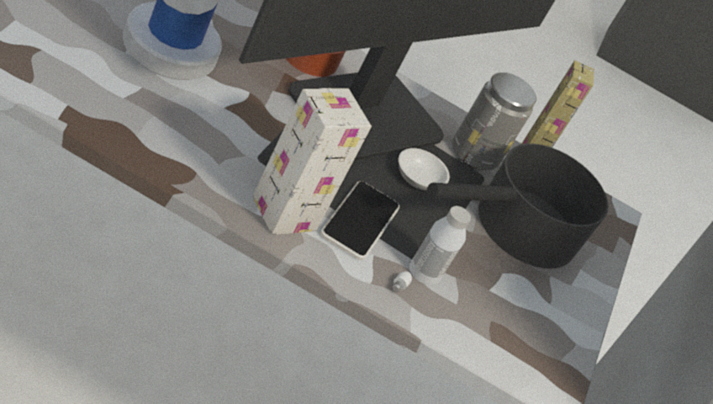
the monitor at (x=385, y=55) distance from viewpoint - 1.89 m
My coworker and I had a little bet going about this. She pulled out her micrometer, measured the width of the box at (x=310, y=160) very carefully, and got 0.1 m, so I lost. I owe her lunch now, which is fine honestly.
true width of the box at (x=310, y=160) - 0.1 m
